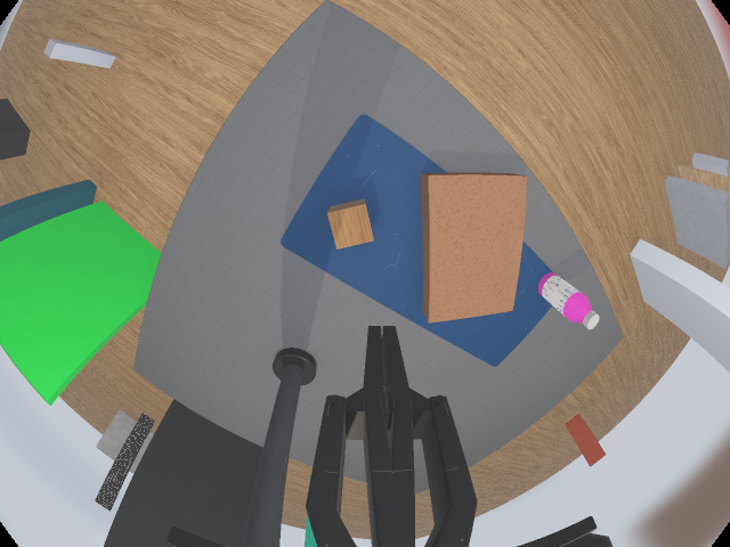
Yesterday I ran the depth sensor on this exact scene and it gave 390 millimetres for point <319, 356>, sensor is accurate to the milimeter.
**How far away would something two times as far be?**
Going by the figure you gave, it's 780 millimetres.

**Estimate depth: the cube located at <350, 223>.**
That's 272 millimetres.

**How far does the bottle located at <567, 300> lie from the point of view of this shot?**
It's 291 millimetres away.

